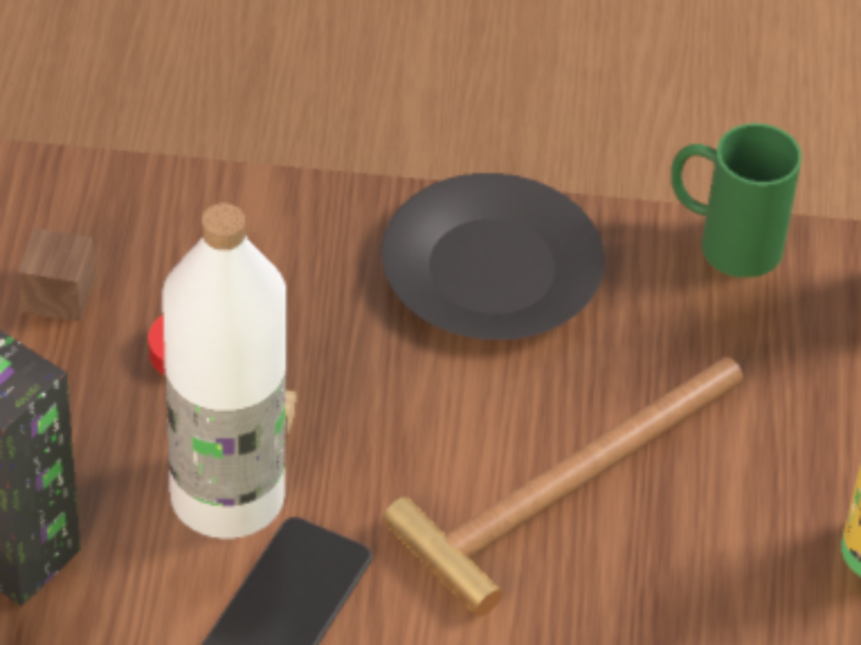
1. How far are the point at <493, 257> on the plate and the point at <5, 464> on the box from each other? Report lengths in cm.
It comes to 54 cm.
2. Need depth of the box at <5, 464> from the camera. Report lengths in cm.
Its depth is about 225 cm.
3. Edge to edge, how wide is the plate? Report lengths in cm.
18 cm or so.
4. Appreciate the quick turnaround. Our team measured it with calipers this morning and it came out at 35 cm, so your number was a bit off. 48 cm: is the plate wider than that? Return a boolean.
False
